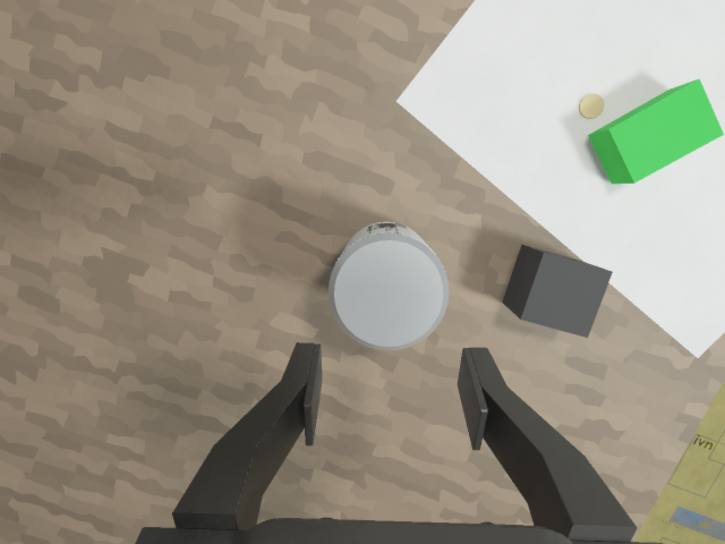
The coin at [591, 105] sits 35.2cm from the camera.
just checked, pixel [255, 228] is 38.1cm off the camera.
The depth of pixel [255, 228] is 38.1cm.
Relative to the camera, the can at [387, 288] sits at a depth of 27.3cm.
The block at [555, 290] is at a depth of 32.9cm.
